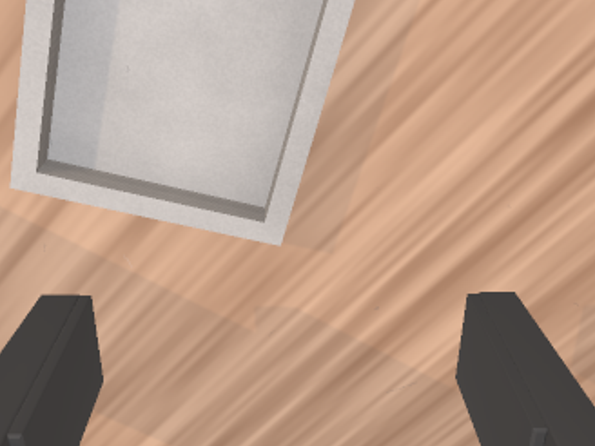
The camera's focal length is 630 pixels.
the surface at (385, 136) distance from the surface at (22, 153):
3 inches
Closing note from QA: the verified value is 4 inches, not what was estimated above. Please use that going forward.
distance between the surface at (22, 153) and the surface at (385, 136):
4 inches
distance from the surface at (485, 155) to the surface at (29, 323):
5 inches
